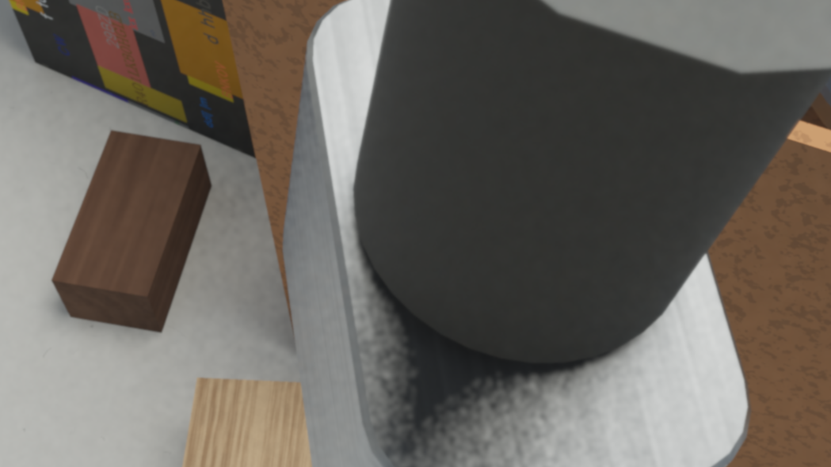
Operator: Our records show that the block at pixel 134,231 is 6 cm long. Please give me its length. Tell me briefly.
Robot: The stated value is 6 cm.
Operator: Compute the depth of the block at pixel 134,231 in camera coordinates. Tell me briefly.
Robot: It's 39.1 cm away.
